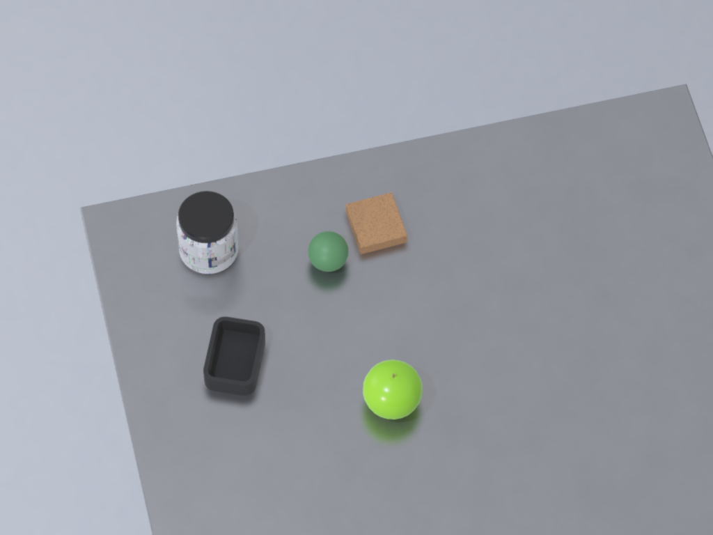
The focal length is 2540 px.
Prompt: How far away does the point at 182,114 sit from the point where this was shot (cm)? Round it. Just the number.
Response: 469

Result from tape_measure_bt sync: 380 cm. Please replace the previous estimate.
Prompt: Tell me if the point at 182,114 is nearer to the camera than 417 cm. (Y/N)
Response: Y

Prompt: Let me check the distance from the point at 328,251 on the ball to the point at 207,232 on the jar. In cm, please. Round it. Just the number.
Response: 14

